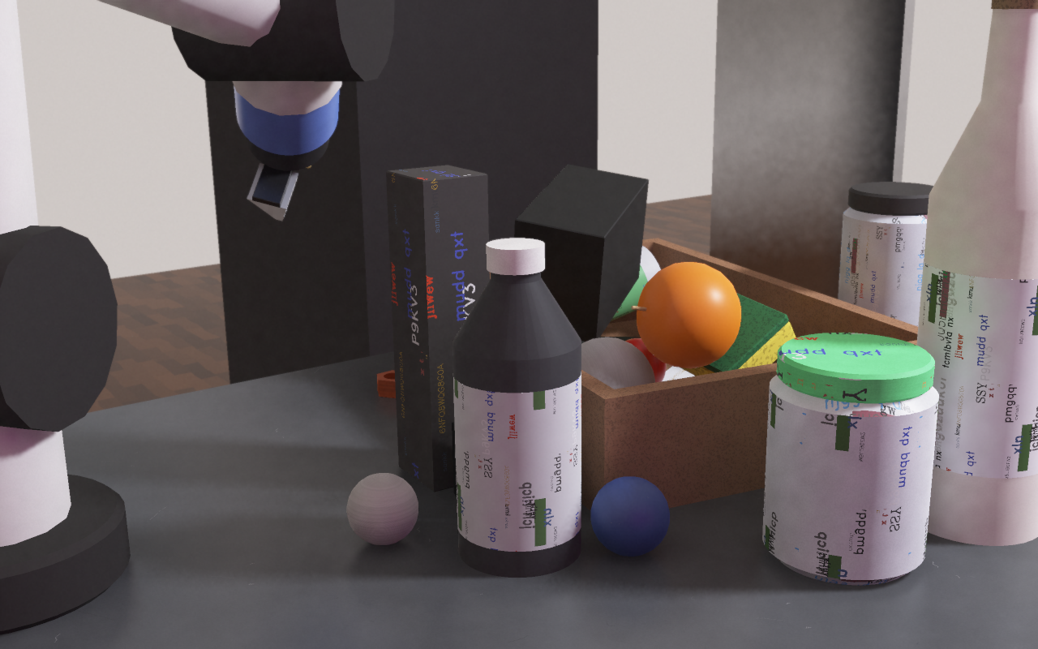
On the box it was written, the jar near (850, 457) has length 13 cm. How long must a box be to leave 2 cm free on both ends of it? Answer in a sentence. Going by the figure you gave, it's 17 cm.
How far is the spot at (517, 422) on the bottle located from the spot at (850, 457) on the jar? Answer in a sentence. It comes to 16.3 cm.
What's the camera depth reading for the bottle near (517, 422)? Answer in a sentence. The depth is 58.3 cm.
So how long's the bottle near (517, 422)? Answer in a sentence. It's 17.4 cm long.
